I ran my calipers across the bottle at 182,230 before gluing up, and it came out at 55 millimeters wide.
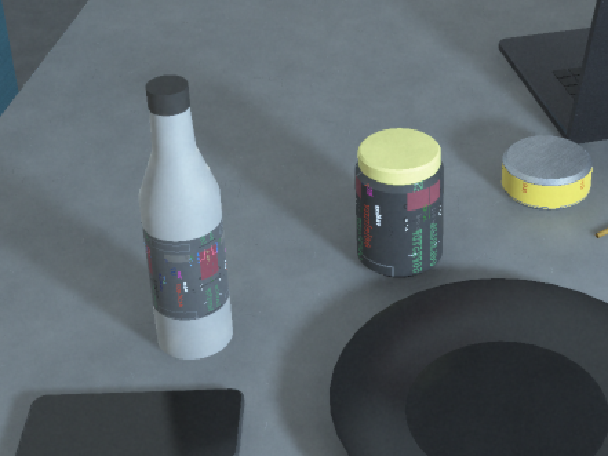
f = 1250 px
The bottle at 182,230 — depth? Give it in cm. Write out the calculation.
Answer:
Actual span = 5.5 cm (from the question)
Edges: (142, 222), (220, 211)
Apparent span = sqrt((220 - 142)^2 + (222 - 211)^2) = 79 px
Depth = focal length * actual span / apparent span = 1250 * 5.5 / 79 = 87.0 cm
